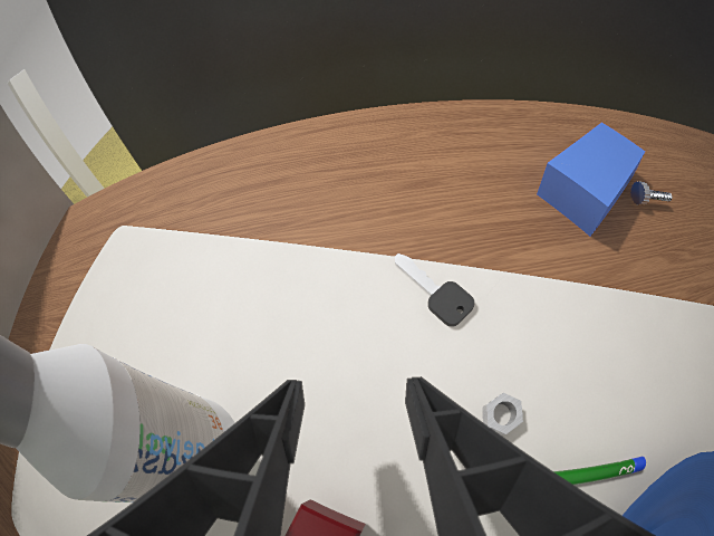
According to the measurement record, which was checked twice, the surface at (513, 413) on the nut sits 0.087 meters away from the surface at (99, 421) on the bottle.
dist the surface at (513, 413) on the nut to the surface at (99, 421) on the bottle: 0.087 meters.
